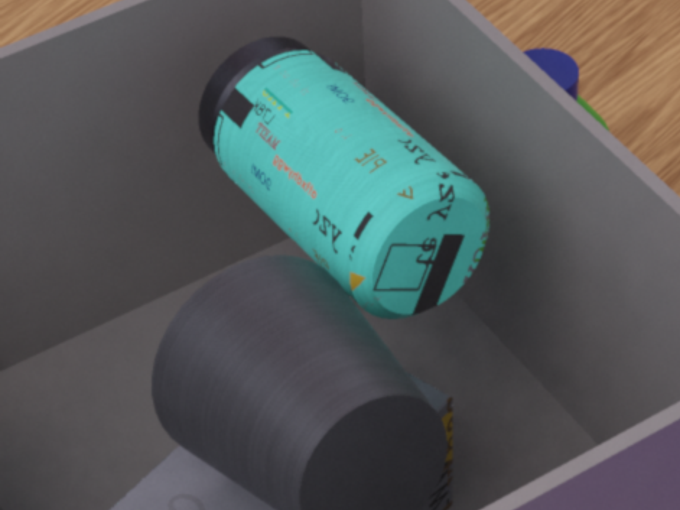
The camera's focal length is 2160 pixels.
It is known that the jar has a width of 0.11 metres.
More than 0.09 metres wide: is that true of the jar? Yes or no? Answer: Yes
